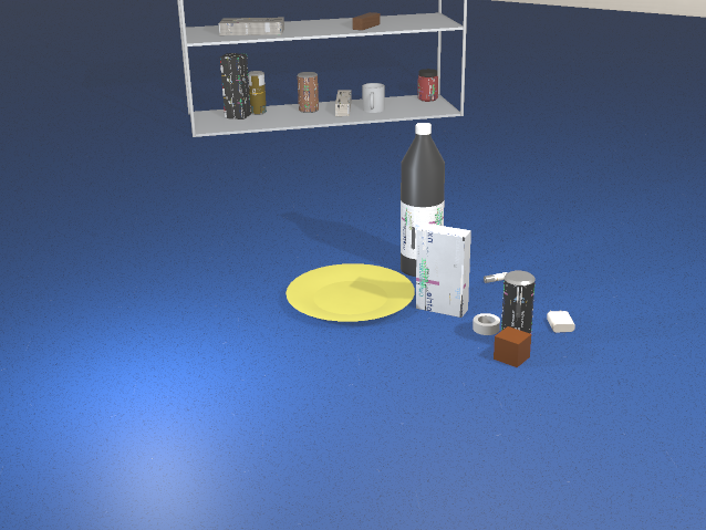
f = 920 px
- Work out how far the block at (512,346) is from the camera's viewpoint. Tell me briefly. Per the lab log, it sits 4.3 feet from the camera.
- The depth is 4.3 feet.
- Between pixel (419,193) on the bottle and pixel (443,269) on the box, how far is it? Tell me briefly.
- 0.5 feet
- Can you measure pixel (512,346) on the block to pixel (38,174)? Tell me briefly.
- Straight line: 4.3 feet.
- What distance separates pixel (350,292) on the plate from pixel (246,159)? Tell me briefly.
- I get 2.5 feet.
